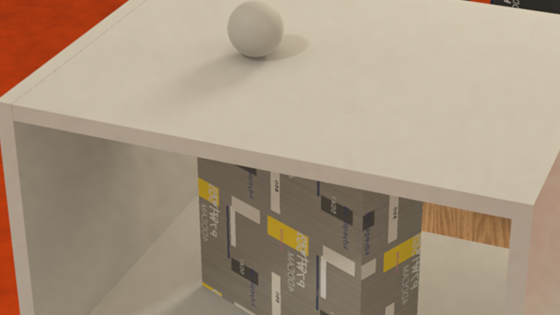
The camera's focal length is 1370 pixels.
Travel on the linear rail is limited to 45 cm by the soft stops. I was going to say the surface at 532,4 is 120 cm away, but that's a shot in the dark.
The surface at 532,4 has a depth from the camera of 130 cm.
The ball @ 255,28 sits 94 cm from the camera.
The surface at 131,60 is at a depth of 96 cm.
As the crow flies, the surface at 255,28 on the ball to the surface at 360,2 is 14 cm.
